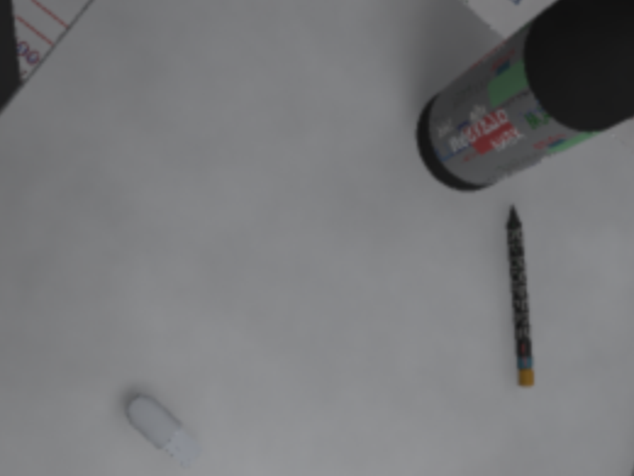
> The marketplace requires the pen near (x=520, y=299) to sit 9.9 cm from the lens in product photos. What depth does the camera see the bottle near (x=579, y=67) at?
About 31.5 cm.
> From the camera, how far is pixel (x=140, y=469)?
About 34.6 cm.
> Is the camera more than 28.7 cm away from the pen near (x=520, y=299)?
Yes.
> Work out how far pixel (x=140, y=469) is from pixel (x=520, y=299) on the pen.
About 21.5 cm.
